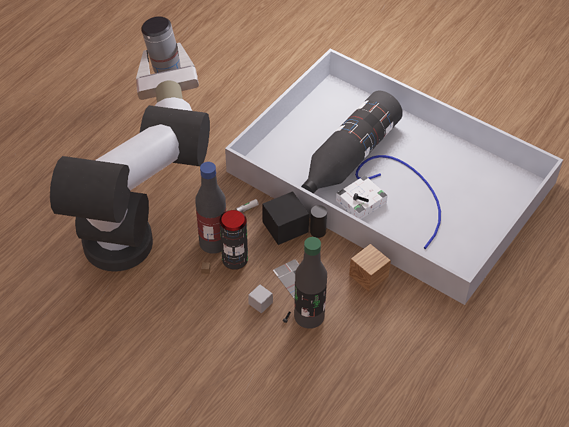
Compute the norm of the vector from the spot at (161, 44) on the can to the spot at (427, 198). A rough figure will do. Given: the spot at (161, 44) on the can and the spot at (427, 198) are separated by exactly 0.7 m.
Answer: That's given as 0.7 m.
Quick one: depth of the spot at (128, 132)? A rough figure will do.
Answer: That's 2.4 m.
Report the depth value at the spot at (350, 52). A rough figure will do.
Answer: 2.6 m.
